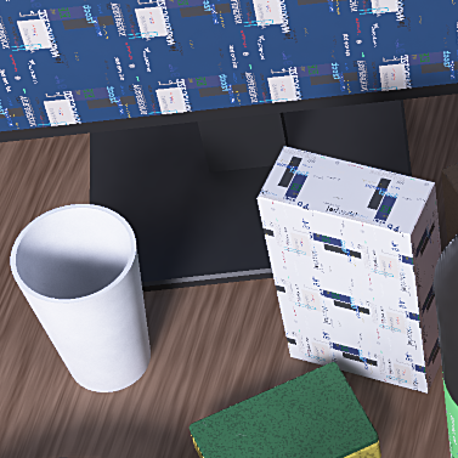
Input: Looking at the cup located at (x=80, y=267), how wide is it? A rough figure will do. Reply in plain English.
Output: The true width of the cup located at (x=80, y=267) is 7 cm.
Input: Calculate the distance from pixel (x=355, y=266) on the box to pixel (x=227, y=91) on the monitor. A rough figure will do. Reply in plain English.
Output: Pixel (x=355, y=266) on the box and pixel (x=227, y=91) on the monitor are 19 cm apart.
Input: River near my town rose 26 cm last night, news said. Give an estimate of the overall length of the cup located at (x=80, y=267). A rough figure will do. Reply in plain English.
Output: The overall length of the cup located at (x=80, y=267) works out to 12 cm.
